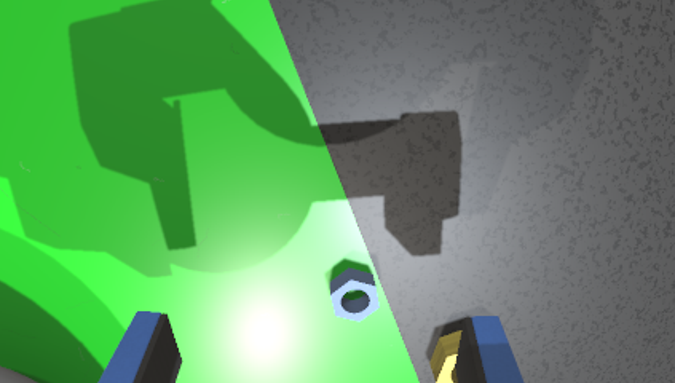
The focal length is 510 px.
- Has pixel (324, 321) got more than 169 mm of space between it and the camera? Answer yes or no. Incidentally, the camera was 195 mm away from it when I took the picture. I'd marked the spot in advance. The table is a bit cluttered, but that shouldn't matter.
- yes
